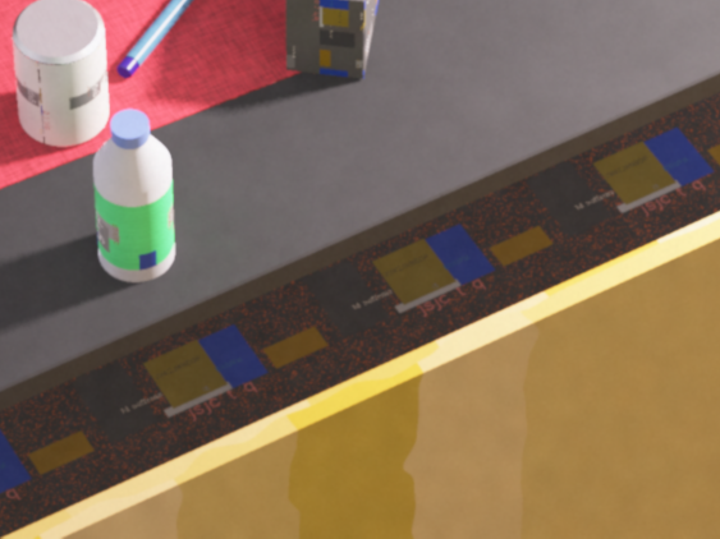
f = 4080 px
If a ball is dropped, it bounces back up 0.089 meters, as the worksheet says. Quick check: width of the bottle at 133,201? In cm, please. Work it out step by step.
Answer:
Distance from the camera ≈ 318.5 cm
Edge pixels: (94, 197), (172, 194)
Span in pixels = √((172 − 94)² + (197 − 194)²) = 78 px
True span = distance from the camera × span in pixels / focal length = 318.5 × 78 / 4080 = 6.1 cm
